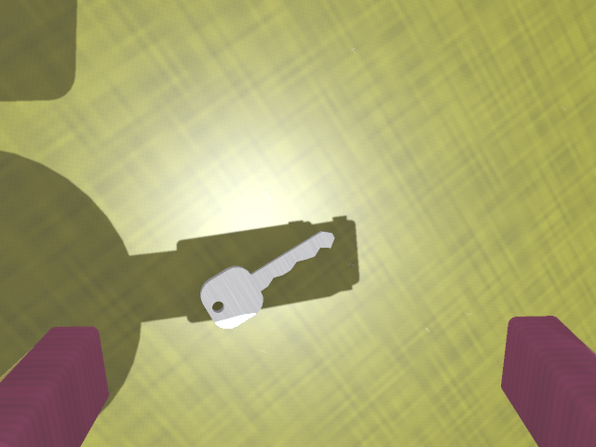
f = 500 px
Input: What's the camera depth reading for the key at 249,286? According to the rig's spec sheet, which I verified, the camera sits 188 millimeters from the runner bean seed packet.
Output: 171 millimeters
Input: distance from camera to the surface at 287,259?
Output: 175 millimeters
